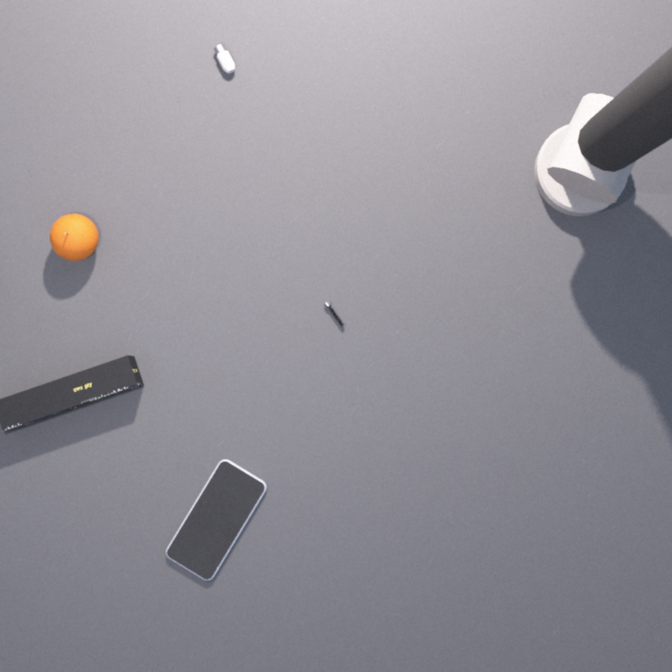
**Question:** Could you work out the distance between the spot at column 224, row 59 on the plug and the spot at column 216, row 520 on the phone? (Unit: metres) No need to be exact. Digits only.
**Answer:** 0.7

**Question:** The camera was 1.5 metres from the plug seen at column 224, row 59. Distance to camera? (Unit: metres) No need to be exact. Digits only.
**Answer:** 1.5

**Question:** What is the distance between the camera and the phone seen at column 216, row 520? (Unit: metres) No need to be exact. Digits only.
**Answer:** 1.5

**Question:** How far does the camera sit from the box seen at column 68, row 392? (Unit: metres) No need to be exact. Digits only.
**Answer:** 1.4

